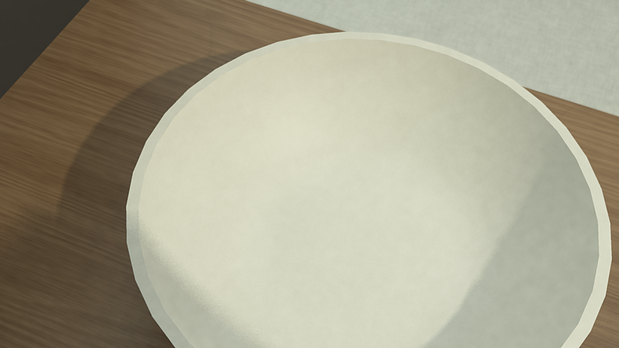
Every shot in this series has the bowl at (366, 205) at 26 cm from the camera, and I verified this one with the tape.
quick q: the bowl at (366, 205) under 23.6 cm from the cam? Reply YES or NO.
NO
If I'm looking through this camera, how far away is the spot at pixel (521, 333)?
21.8 cm
